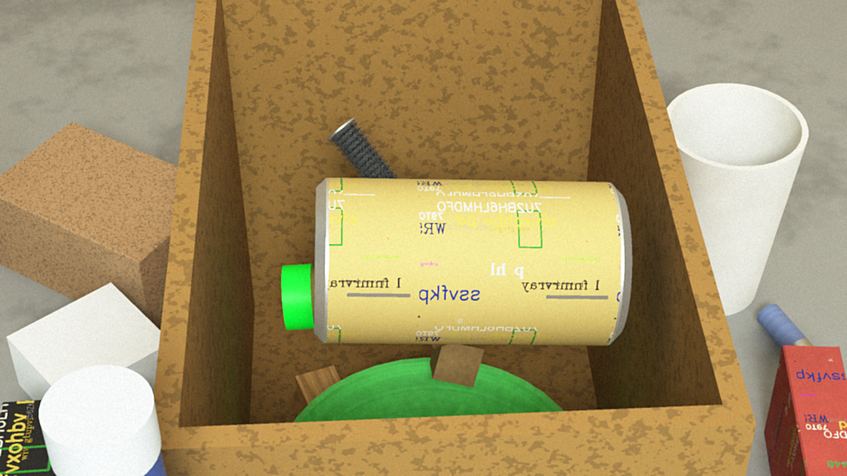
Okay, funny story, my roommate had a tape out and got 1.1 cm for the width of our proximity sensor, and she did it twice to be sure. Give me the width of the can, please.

6.4 cm or so.

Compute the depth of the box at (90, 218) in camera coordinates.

Depth: 83.6 cm.

